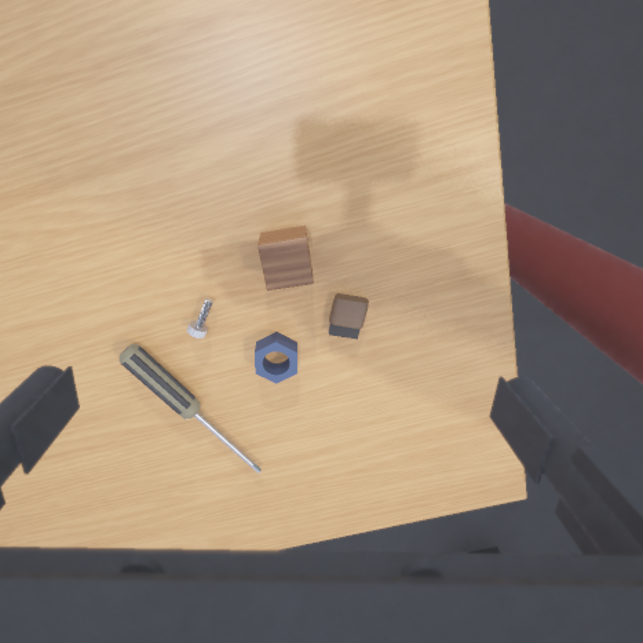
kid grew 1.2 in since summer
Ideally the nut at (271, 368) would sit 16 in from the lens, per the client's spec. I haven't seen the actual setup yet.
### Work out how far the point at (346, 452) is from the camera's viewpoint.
15.6 in.

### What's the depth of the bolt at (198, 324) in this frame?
12.7 in.

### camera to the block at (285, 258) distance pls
11.1 in.

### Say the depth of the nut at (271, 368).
13.5 in.

